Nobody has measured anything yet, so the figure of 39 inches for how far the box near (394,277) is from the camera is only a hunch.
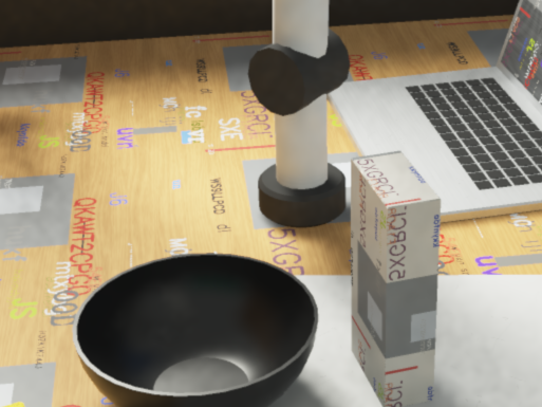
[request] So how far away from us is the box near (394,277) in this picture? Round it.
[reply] The camera is separated from the box near (394,277) by 33 inches.
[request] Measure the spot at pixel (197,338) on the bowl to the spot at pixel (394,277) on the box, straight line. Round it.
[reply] Taking depth into account, the spot at pixel (197,338) on the bowl and the spot at pixel (394,277) on the box are 8 inches apart.
